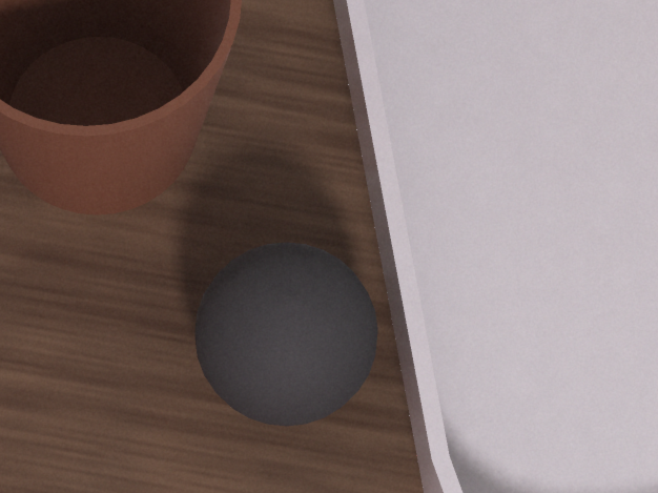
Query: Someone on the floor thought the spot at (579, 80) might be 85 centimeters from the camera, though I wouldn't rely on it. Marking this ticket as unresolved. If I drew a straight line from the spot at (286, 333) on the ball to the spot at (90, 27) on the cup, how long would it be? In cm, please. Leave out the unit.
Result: 13.4
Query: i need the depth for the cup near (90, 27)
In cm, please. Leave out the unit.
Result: 104.5
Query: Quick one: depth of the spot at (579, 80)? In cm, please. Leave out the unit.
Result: 104.9
